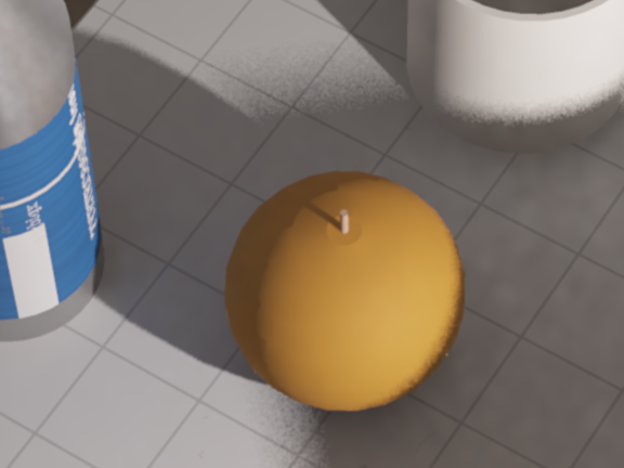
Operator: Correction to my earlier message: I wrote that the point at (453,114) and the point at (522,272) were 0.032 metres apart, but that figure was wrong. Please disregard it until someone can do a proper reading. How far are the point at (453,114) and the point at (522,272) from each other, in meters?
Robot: 0.065 metres
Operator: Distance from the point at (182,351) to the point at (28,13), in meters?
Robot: 0.16 metres
